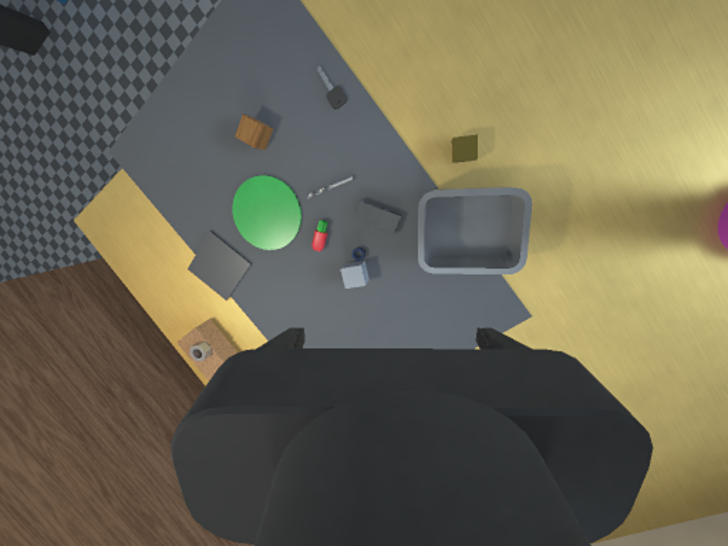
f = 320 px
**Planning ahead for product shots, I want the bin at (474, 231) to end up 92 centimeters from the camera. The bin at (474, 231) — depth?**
Roughly 41 centimeters

